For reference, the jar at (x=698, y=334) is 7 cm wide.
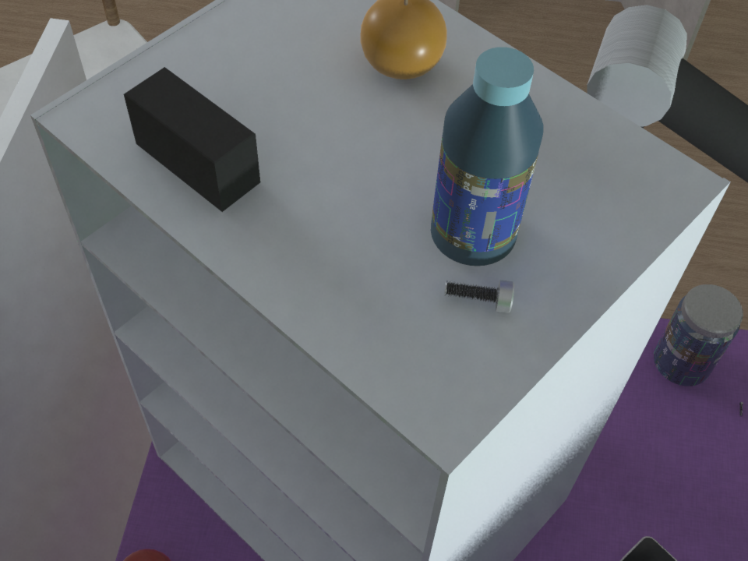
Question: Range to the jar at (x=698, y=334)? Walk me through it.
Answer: True size = 7.0 cm (given)
Opposite edges: (671, 319), (724, 351)
Apparent size = sqrt((724 - 671)**2 + (351 - 319)**2) = 62 px
Focal length ~ 970 px
Depth = focal length * true size / apparent size = 970 * 7.0 / 62 = 109.5 cm
